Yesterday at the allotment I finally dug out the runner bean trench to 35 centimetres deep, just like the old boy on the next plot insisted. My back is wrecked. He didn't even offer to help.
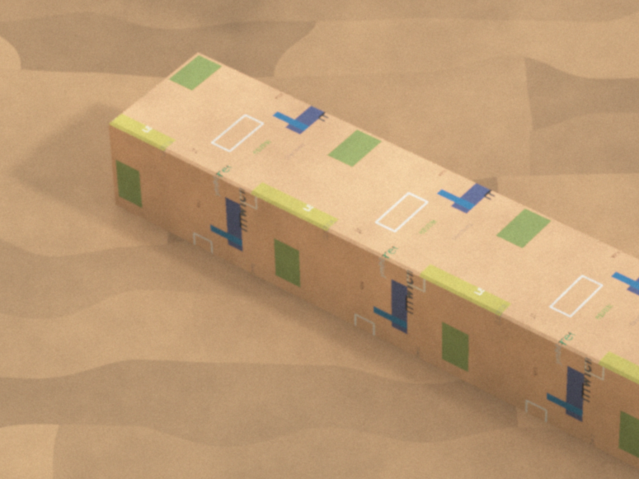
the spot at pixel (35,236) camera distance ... 101 centimetres
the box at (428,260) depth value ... 95 centimetres
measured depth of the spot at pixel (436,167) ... 98 centimetres
